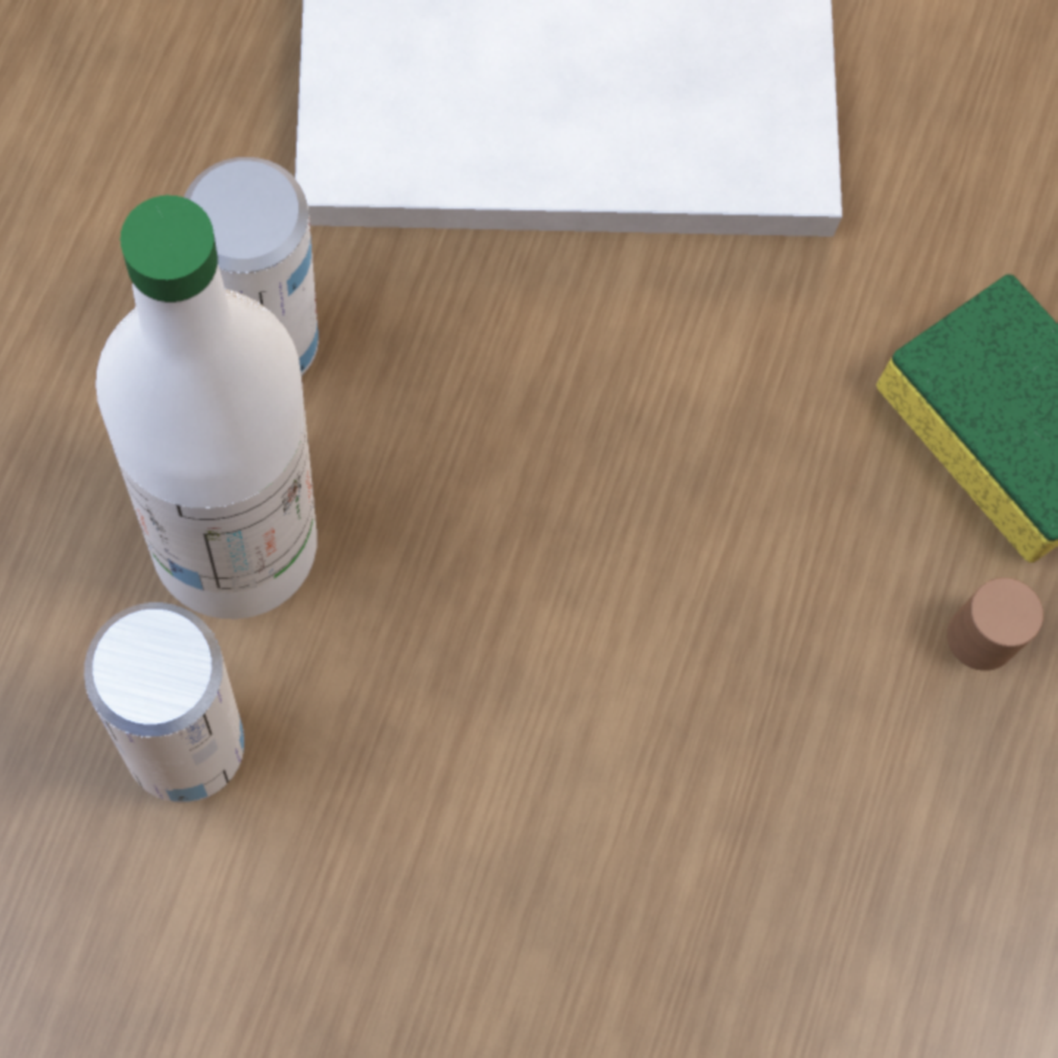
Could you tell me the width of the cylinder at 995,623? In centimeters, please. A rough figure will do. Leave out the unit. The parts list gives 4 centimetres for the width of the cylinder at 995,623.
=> 4
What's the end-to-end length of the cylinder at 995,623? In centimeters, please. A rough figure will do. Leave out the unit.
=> 6
